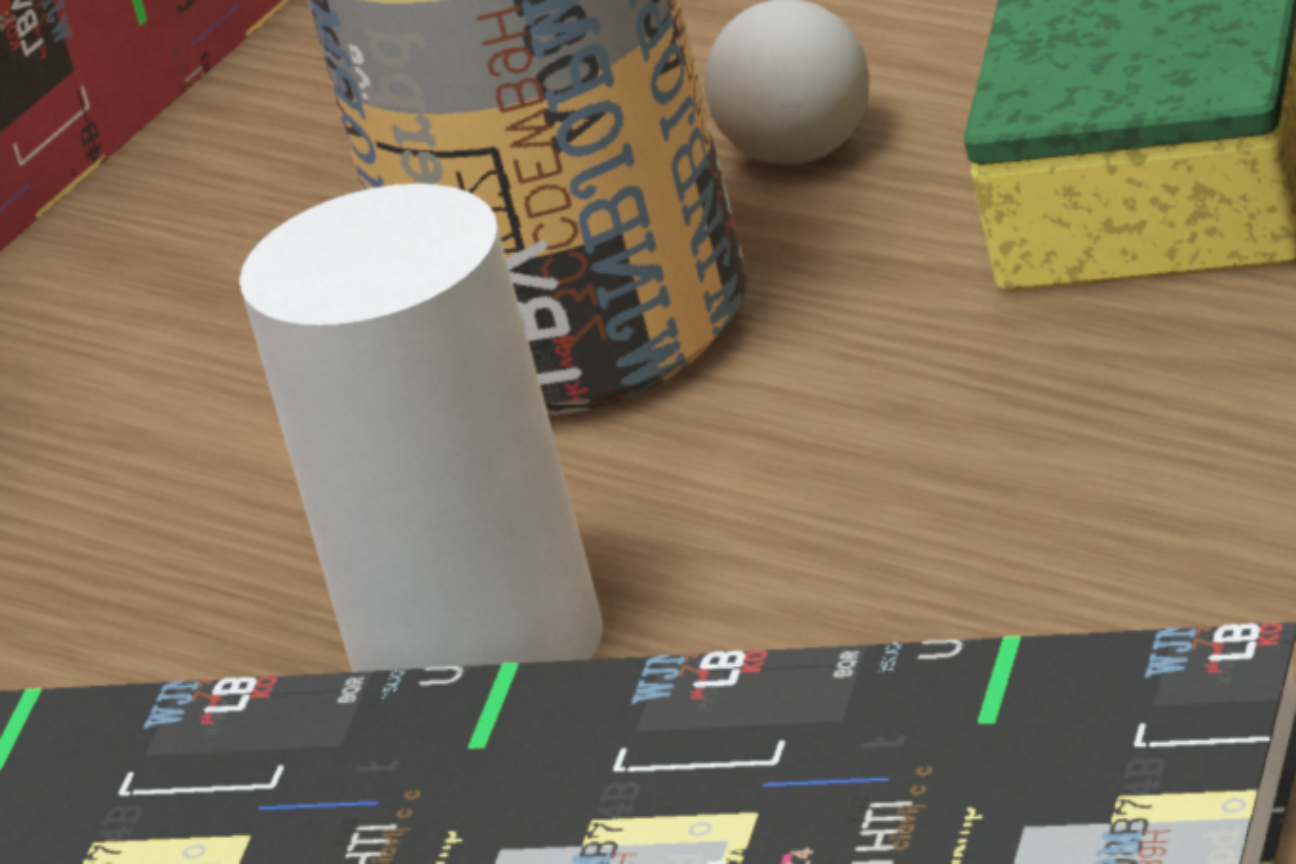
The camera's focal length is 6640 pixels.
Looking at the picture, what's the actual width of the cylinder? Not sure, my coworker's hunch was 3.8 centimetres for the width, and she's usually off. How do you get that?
Depth ≈ 110.4 cm
Edge pixels: (294, 473), (544, 406)
Size in the image = √((544 - 294)² + (473 - 406)²) = 259 px
Actual size = depth · size in the image / focal length = 110.4 · 259 / 6640 = 4.3 cm
